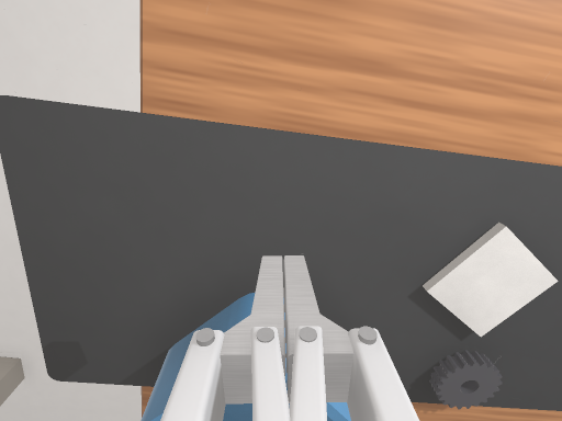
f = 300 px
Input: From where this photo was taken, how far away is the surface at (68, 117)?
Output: 161 mm
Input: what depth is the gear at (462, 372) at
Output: 226 mm
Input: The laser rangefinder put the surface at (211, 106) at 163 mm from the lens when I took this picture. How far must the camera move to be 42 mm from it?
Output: 121 mm
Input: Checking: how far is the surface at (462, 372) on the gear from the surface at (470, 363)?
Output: 9 mm
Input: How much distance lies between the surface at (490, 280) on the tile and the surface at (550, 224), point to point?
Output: 52 mm
